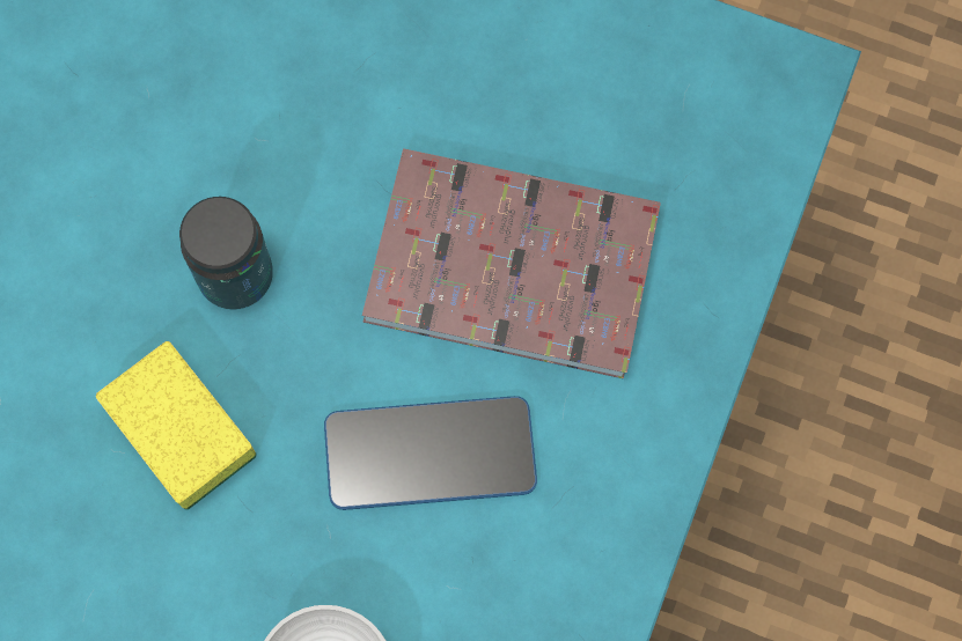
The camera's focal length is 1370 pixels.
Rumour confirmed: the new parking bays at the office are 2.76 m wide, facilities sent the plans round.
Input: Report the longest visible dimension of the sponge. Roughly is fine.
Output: 0.11 m.
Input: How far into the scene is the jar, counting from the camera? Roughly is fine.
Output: 1 m.
